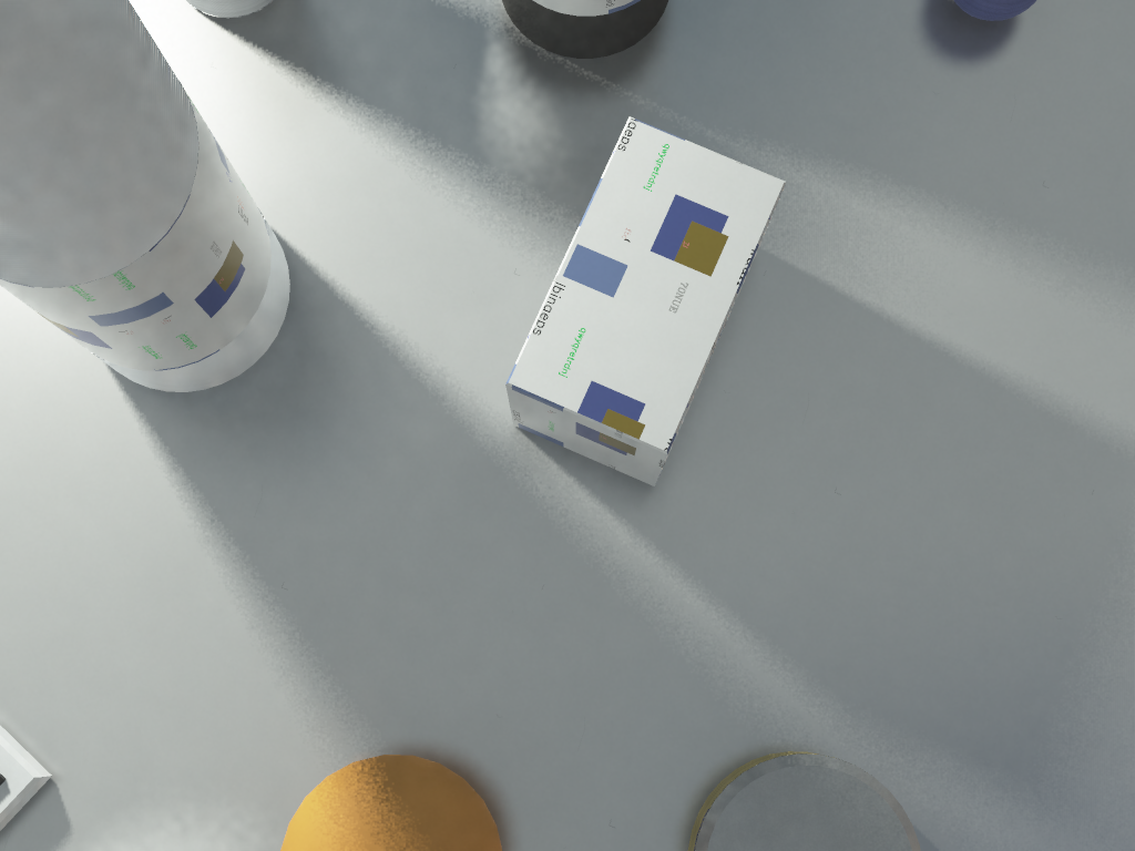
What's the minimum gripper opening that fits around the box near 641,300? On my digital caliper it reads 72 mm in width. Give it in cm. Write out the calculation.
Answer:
Actual size = 7.2 cm (from the question)
There's nothing to calculate: the width is 7.2 cm.
